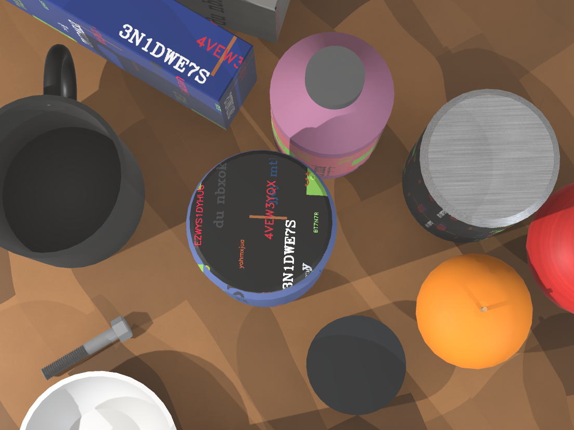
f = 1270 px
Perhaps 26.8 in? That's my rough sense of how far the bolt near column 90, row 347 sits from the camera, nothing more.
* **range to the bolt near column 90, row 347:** 29.7 in
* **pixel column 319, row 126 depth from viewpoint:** 25.9 in
